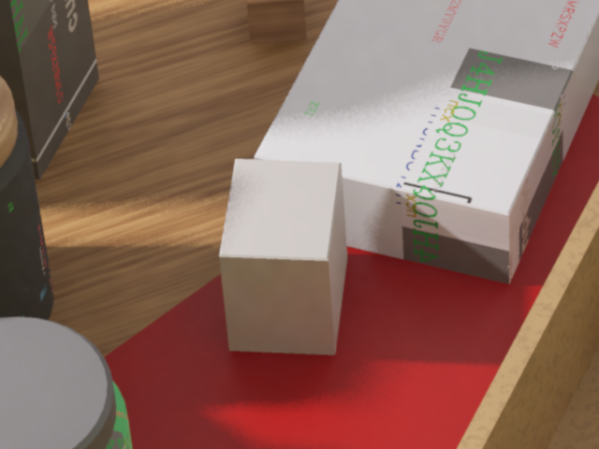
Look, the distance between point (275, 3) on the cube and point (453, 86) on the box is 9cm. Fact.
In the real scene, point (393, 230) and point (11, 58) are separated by 14cm, point to point.
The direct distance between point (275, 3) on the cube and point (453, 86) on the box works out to 9cm.
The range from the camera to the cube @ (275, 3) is 107cm.
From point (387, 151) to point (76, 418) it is 18cm.
